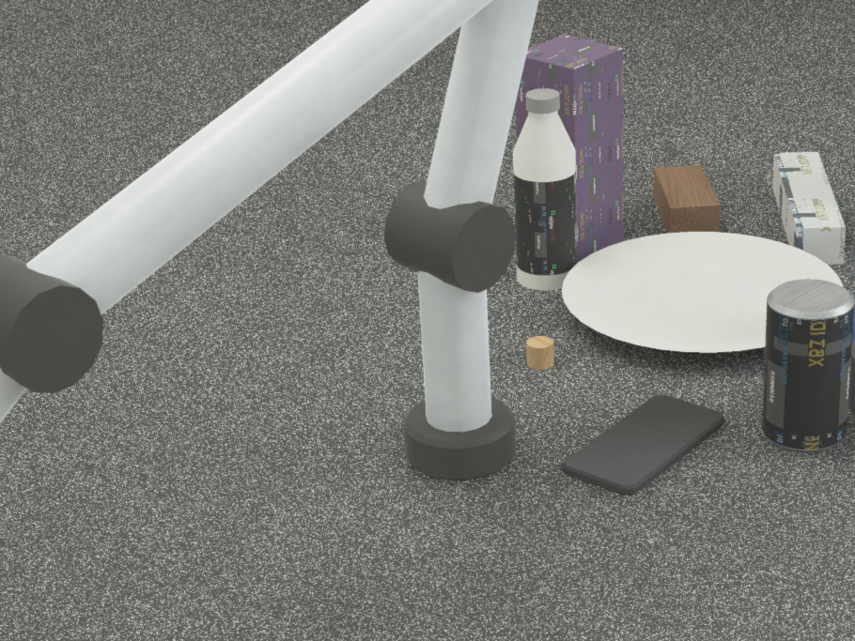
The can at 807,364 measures 6 cm across.
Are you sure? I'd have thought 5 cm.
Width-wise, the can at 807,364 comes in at 6 cm.
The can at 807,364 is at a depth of 145 cm.
